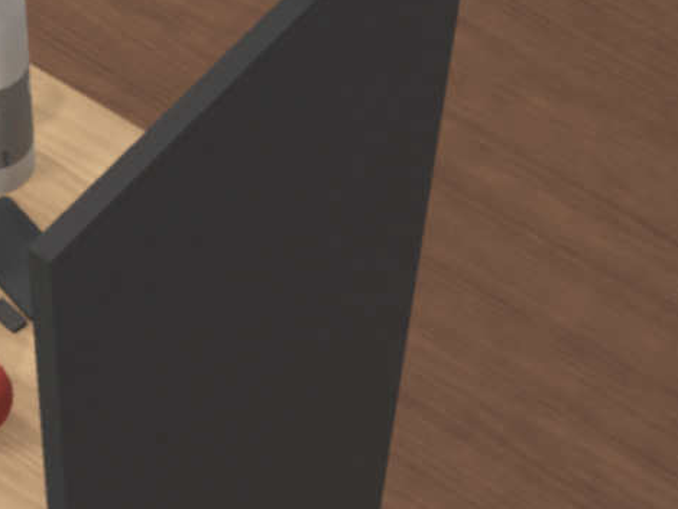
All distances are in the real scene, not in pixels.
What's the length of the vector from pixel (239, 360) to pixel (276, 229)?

14 centimeters

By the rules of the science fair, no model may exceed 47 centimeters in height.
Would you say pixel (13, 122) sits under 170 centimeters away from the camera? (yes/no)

no

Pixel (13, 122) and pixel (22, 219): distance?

10 centimeters

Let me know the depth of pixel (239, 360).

188 centimeters

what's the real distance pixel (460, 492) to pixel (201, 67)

87 centimeters

